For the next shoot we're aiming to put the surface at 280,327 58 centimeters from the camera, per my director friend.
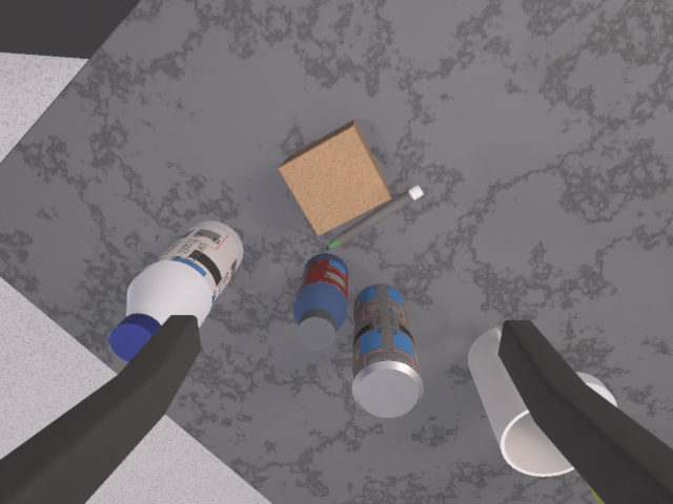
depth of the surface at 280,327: 46 centimeters
